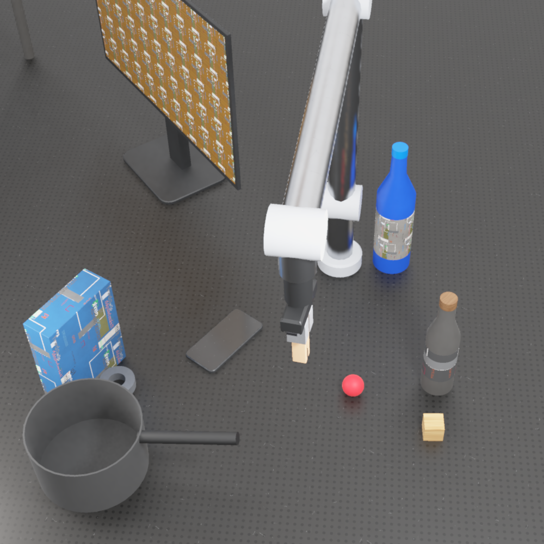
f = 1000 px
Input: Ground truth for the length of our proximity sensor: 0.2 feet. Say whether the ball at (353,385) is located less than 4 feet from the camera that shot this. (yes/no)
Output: No
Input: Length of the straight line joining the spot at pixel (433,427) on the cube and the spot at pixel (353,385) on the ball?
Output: 0.5 feet
